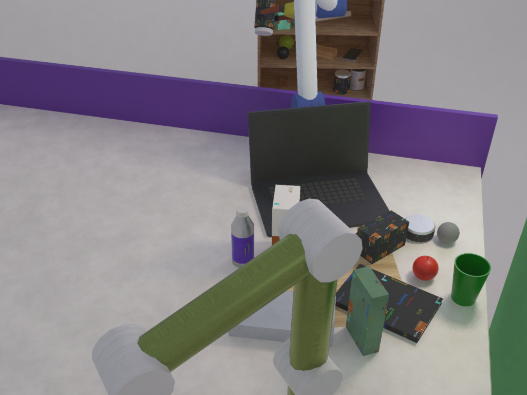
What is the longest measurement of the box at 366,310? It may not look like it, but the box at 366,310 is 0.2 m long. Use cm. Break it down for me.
True size = 20.0 cm (as stated)
Answer: 20.0 cm
